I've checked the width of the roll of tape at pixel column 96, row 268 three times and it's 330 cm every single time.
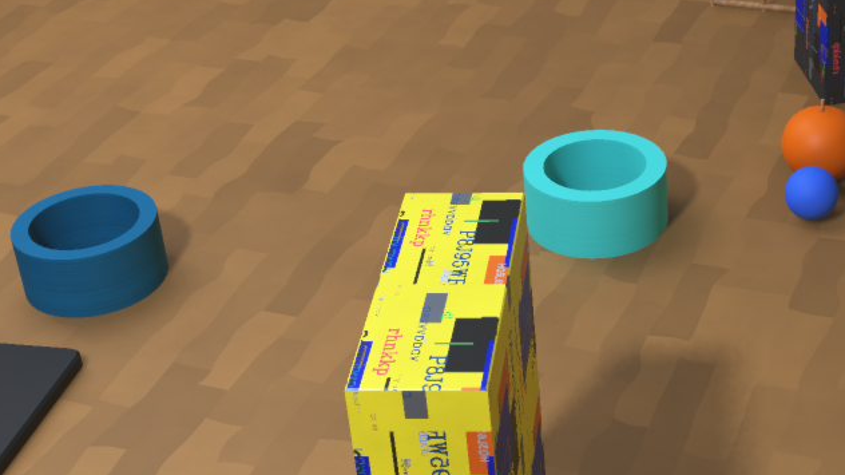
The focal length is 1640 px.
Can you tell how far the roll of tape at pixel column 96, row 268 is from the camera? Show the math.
330 cm can't be right, so I'll go by the picture.
True size ≈ 9.6 cm
Edges: (19, 268), (161, 233)
Size in the image = sqrt((161 - 19)^2 + (268 - 233)^2) = 146 px
Depth = focal length * true size / size in the image = 1640 * 9.6 / 146 = 107.8 cm
